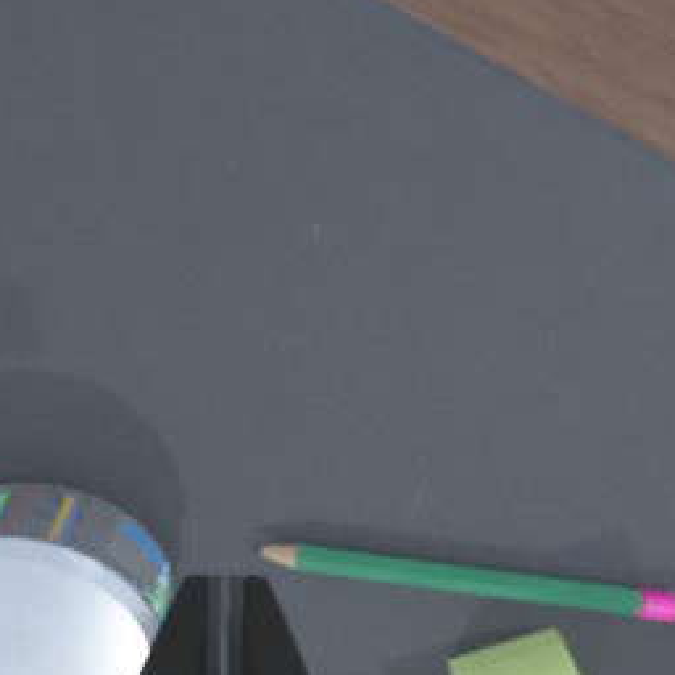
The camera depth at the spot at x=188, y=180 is 16.7 cm.
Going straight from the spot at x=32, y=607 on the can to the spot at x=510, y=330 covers 15.8 cm.
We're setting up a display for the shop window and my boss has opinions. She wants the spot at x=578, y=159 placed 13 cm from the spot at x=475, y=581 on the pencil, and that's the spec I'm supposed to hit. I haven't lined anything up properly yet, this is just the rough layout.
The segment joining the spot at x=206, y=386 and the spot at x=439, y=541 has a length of 9.6 cm.
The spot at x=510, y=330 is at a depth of 19.1 cm.
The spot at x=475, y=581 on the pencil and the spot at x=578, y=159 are 12.9 cm apart.
